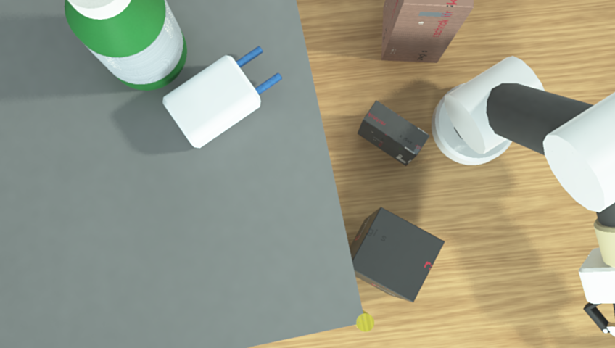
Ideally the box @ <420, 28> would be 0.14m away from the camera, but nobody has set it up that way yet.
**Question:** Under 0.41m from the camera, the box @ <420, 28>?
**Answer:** no

